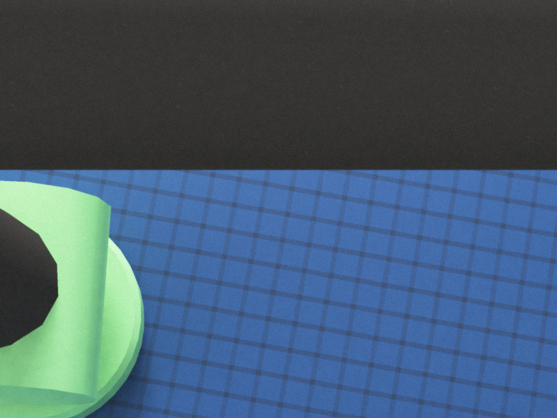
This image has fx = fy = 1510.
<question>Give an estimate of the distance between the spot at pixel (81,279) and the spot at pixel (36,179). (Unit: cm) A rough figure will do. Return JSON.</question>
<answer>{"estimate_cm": 17}</answer>
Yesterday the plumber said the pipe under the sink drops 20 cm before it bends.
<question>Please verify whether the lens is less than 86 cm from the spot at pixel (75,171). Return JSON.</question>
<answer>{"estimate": false}</answer>
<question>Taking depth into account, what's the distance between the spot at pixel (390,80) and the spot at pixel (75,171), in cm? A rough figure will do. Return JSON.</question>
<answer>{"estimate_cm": 57}</answer>
